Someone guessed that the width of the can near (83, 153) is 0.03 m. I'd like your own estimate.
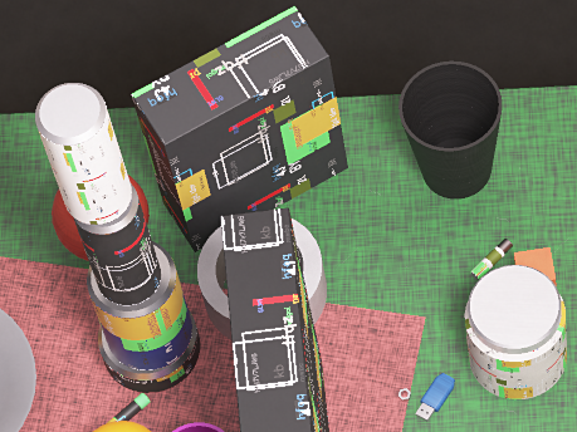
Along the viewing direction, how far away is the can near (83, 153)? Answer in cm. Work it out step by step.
Physical size ~ 5.1 cm
Opposite edges: (51, 164), (116, 142)
Size in the image = sqrt((116 - 51)**2 + (164 - 142)**2) = 69 px
Focal length ~ 2940 px
Distance from the camera = focal length * physical size / size in the image = 2940 * 5.1 / 69 = 217.3 cm
